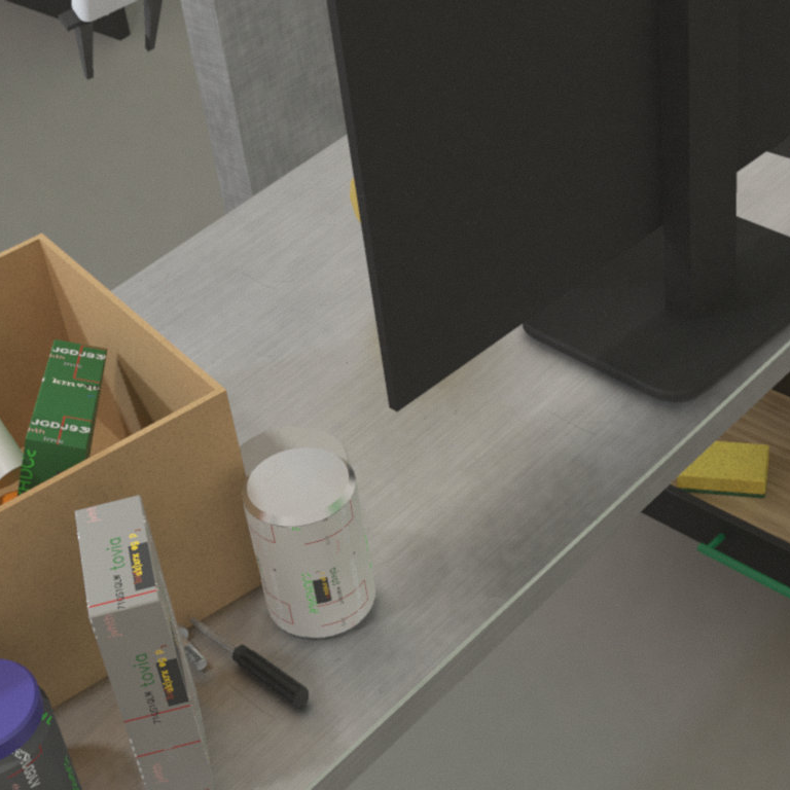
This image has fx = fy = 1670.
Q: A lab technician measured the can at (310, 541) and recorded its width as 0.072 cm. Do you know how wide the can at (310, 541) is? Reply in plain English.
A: That 0.072 cm doesn't fit this picture. I'd estimate 0.072 metres.
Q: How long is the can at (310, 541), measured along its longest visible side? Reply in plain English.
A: Roughly 0.126 metres.
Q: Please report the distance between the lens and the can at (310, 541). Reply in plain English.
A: Depth: 1.051 metres.
